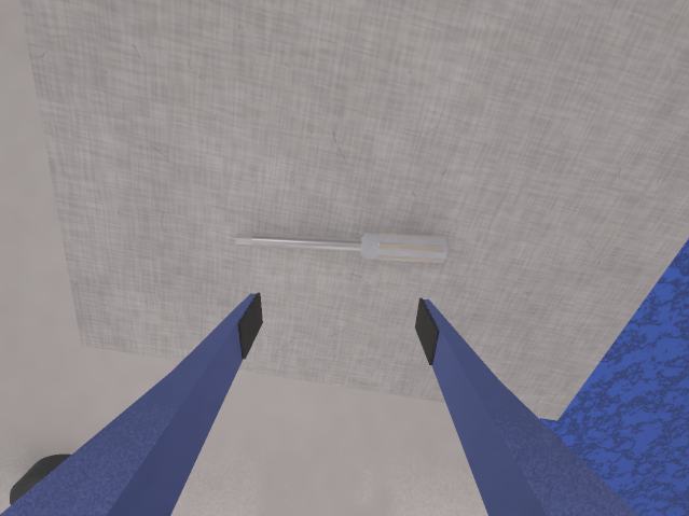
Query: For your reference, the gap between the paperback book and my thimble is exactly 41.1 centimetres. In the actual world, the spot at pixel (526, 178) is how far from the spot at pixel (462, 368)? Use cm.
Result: approximately 13.5 cm
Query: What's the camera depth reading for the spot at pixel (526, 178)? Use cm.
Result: approximately 15.8 cm
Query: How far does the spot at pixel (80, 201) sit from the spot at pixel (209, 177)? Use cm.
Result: approximately 8.1 cm
